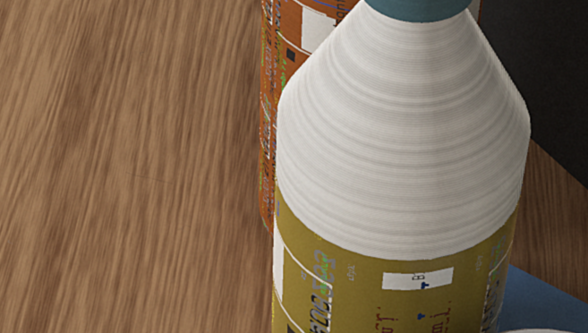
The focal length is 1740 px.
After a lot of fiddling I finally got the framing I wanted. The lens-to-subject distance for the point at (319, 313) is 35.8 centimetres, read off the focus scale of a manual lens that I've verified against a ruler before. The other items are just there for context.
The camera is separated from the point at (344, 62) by 32.8 centimetres.
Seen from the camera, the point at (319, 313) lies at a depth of 35.8 centimetres.
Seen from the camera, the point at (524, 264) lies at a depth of 45.4 centimetres.
